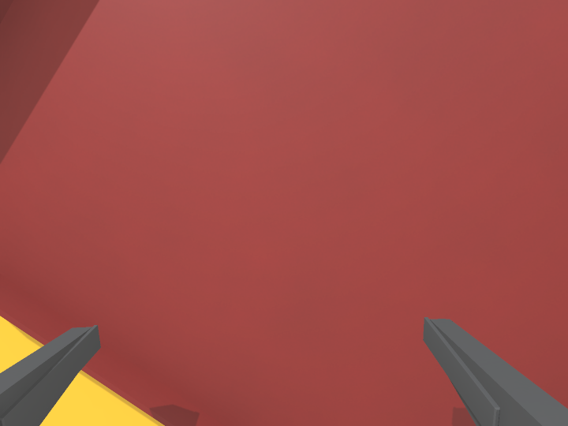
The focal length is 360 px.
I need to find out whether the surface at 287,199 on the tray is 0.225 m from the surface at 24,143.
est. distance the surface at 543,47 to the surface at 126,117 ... 0.157 m
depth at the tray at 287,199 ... 0.144 m
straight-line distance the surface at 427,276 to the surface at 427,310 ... 0.015 m
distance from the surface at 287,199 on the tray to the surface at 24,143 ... 0.105 m
